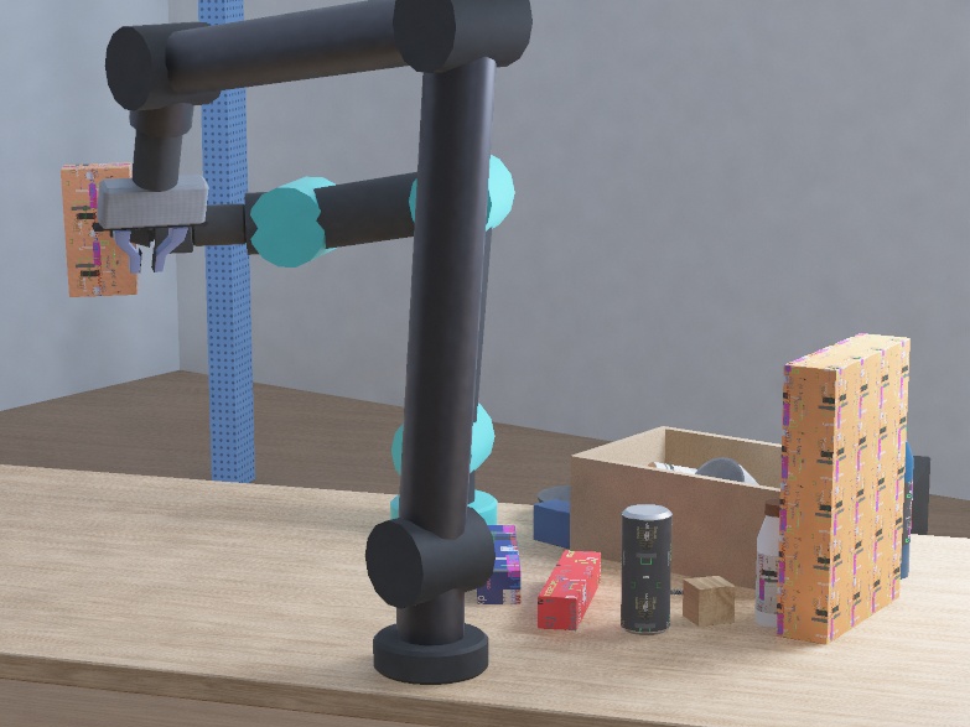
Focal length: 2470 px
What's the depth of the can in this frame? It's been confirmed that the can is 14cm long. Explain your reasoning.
Real span ≈ 14.0 cm (given)
Opposite edges: (646, 504), (646, 634)
Span in the image = 634 − 504 = 130 px
Distance = focal length × real span / span in the image = 2470 × 14.0 / 130 = 266.0 cm
